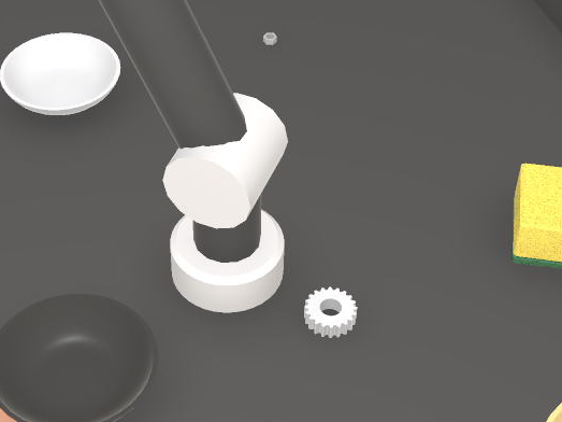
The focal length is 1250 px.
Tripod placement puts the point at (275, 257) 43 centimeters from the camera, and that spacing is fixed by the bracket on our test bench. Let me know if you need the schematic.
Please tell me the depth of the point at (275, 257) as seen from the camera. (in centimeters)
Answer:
43 centimeters
